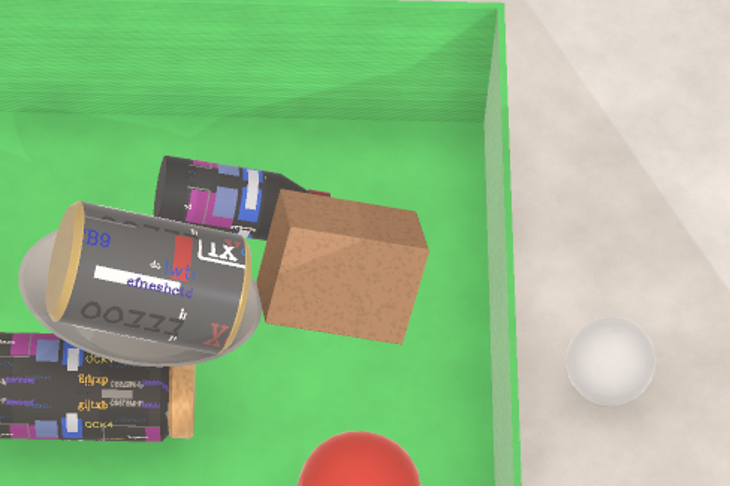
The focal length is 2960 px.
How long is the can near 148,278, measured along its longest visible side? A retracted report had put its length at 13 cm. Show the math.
Depth ≈ 177.6 cm
Opposite edges: (50, 258), (247, 297)
Apparent size = sqrt((247 - 50)^2 + (297 - 258)^2) = 201 px
Real size = depth * apparent size / focal length = 177.6 * 201 / 2960 = 12.1 cm
